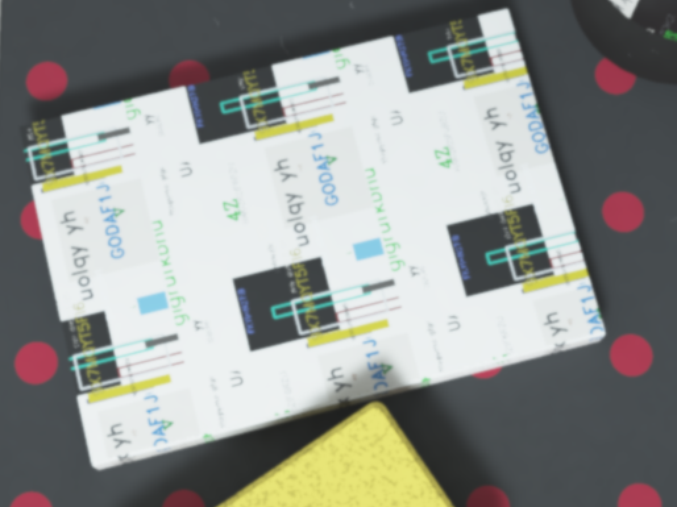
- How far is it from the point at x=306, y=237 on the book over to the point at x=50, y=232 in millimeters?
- approx. 86mm
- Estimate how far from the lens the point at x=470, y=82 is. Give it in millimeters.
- approx. 525mm
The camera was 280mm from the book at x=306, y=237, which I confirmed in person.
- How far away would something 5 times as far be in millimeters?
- 1400mm
